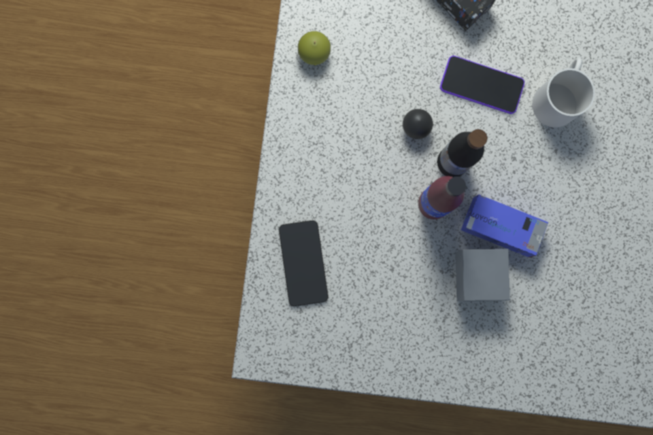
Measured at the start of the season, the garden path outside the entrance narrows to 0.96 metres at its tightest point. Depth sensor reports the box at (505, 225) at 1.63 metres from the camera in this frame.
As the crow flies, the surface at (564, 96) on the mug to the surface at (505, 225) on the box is 0.29 metres.
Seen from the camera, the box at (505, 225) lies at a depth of 1.63 metres.
